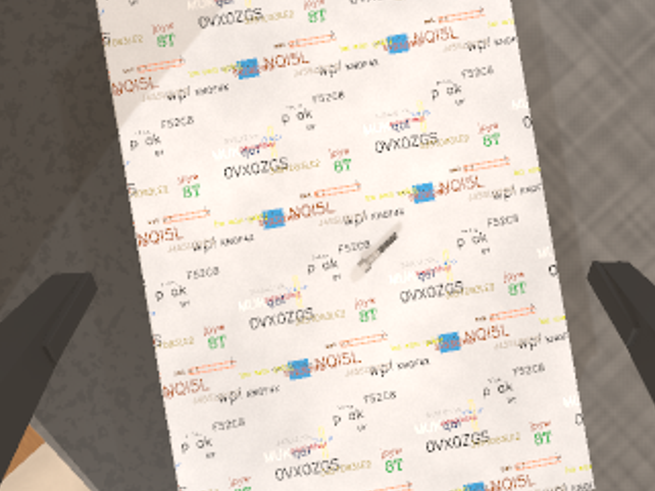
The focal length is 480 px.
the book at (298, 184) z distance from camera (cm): 19.2
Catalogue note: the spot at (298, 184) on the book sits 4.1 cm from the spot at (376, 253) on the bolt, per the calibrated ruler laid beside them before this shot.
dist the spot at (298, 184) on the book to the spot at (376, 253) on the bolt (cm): 4.1
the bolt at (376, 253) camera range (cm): 19.1
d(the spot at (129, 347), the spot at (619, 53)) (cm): 26.9
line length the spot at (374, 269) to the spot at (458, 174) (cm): 5.1
